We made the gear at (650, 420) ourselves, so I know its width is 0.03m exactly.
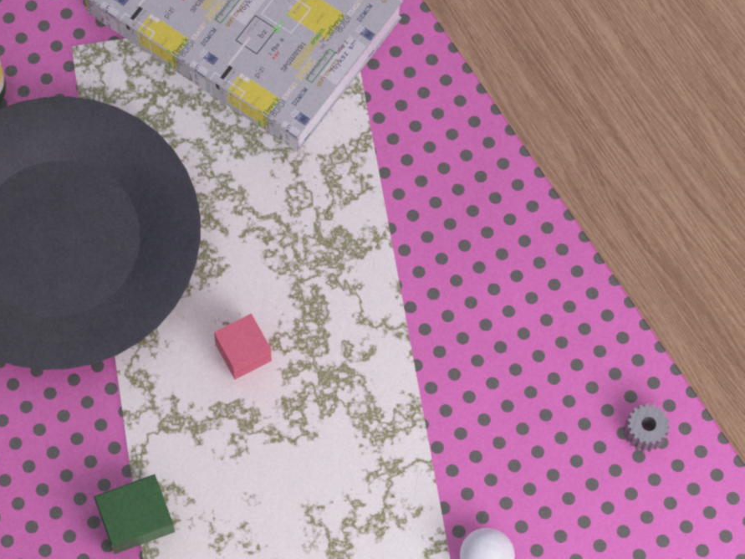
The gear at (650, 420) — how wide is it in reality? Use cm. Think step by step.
Actual size ≈ 3.0 cm (given)
There's nothing to calculate: the width is 3.0 cm.
